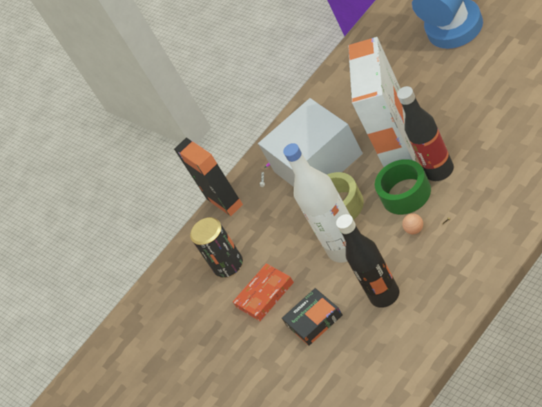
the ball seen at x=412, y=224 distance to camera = 8.8 ft
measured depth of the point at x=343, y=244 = 8.9 ft
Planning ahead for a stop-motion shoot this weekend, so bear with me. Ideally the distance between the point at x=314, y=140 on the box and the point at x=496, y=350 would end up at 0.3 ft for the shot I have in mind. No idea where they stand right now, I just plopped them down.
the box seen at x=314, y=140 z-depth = 9.3 ft
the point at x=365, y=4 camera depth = 13.7 ft
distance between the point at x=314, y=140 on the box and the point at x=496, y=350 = 3.1 ft
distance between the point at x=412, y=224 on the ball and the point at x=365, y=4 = 5.3 ft
